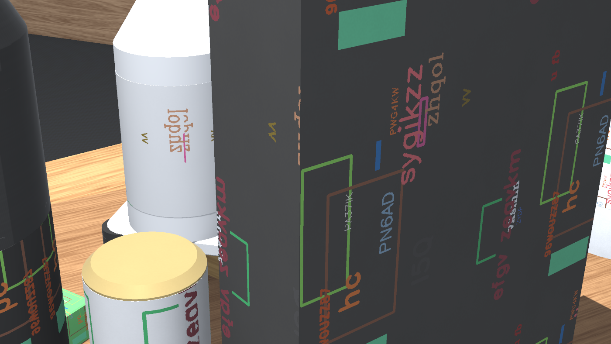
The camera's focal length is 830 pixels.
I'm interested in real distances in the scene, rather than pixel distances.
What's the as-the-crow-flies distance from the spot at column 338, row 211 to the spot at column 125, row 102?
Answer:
16.6 cm.
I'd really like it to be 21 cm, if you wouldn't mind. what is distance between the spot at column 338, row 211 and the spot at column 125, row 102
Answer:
16.6 cm.
